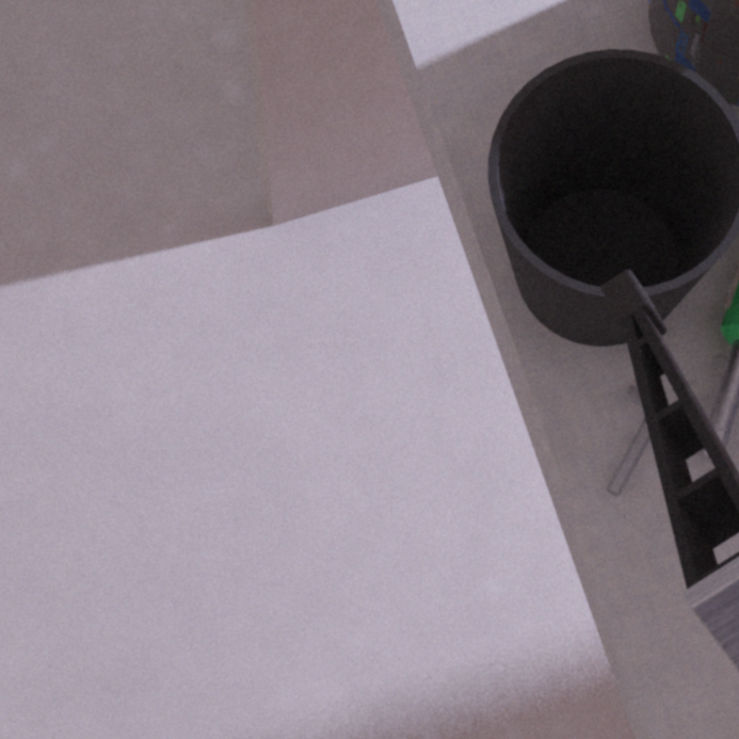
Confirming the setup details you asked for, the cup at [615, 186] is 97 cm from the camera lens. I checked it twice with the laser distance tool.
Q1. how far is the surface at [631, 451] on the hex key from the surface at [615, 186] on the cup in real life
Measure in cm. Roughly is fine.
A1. ~9 cm

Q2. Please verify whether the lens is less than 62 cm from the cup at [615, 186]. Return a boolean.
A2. false

